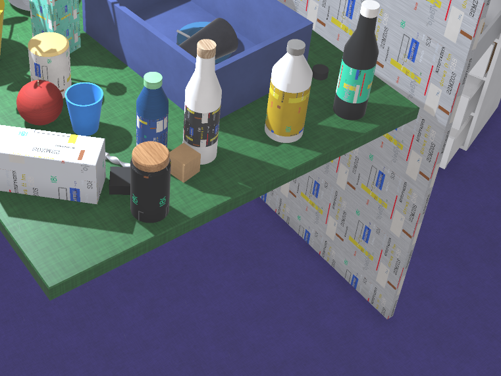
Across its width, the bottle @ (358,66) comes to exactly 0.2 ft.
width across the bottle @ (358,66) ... 0.2 ft
